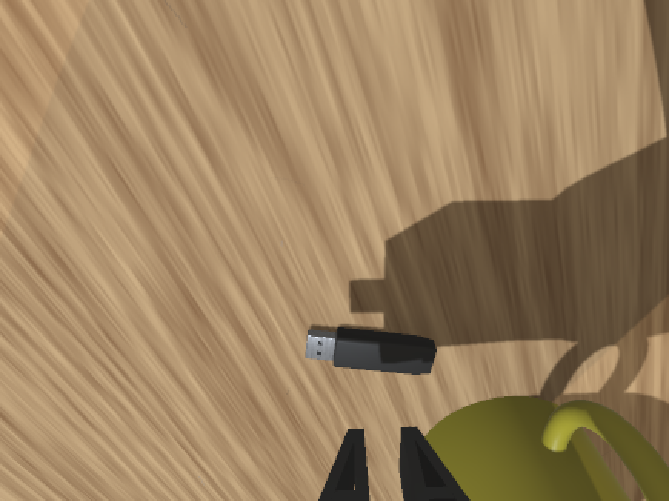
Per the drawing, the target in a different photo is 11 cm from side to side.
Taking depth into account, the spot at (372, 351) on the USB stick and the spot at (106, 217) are 11.3 cm apart.
